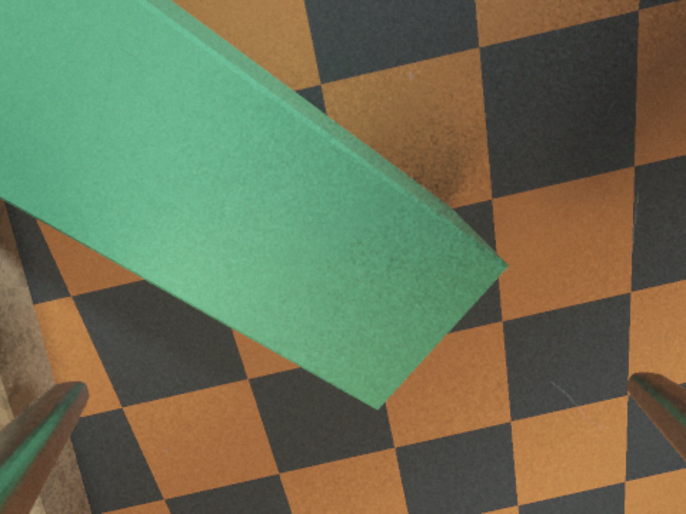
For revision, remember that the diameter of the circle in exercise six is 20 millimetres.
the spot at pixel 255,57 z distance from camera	117 millimetres
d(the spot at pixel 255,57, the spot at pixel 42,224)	65 millimetres
